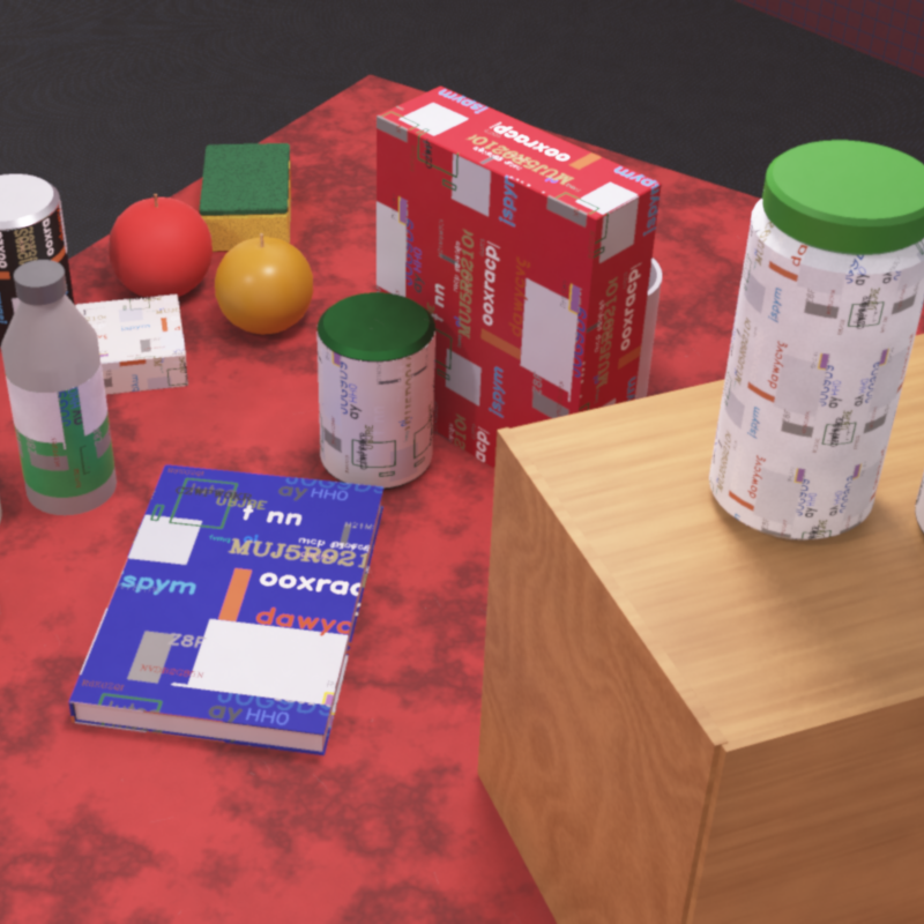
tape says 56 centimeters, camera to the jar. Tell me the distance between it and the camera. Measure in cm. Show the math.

Depth ≈ 56.0 cm (as stated)
So the depth is 56.0 cm.
